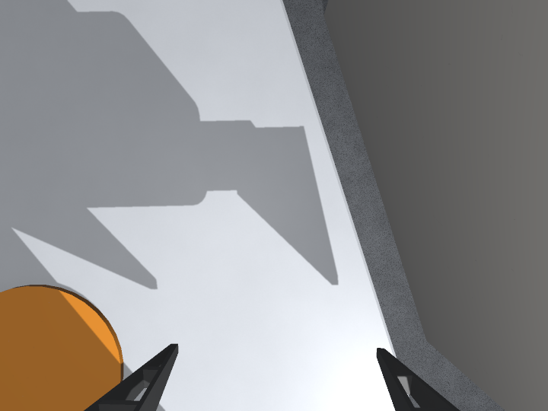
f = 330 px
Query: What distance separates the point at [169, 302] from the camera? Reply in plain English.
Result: I'd estimate 200 millimeters.
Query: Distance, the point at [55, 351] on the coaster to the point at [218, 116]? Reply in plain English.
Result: Approximately 167 millimeters.
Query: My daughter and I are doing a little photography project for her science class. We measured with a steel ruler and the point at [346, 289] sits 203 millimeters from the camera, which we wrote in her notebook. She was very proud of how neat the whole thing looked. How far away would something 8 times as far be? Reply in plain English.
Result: It works out to 1624 millimeters.
